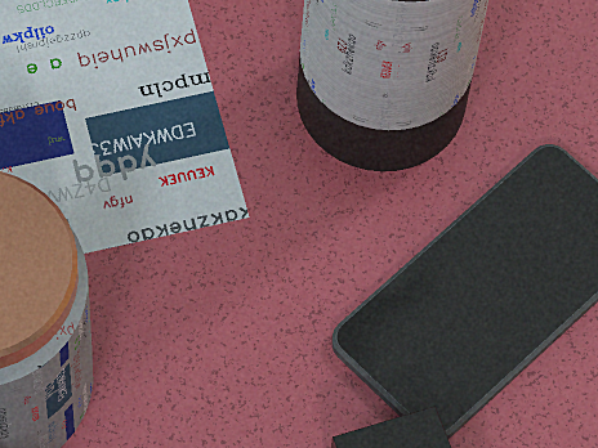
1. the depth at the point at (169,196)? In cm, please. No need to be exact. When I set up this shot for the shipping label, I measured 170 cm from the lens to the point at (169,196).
170 cm
